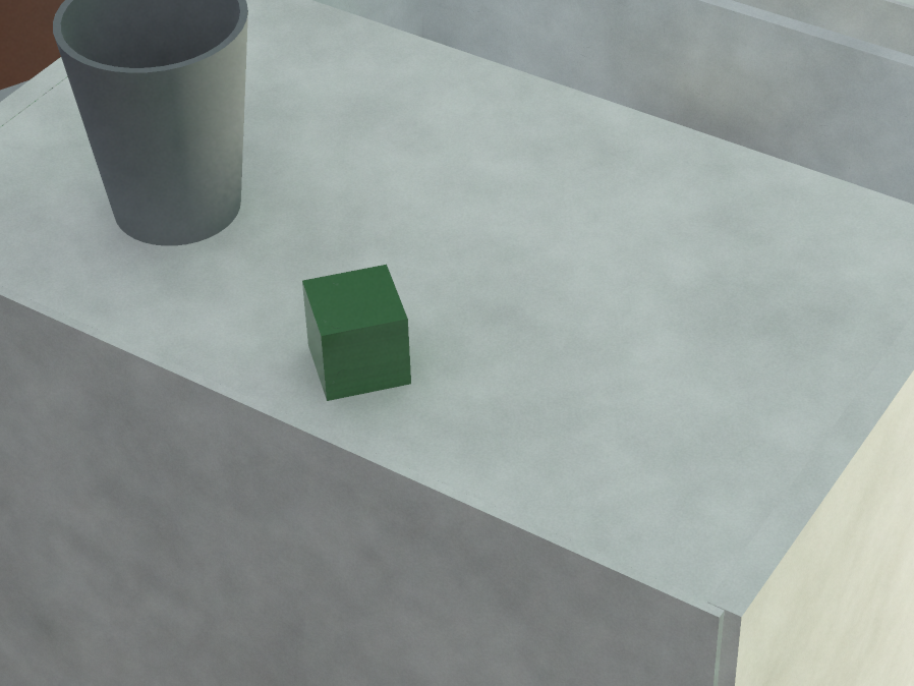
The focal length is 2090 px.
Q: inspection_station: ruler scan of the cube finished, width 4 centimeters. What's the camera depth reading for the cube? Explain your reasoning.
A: Real size ~ 4.0 cm (your figure)
Edge pixels: (309, 341), (407, 322)
Size in pixels = sqrt((407 - 309)**2 + (341 - 322)**2) = 100 px
Distance from the camera = focal length * real size / size in pixels = 2090 * 4.0 / 100 = 83.6 cm
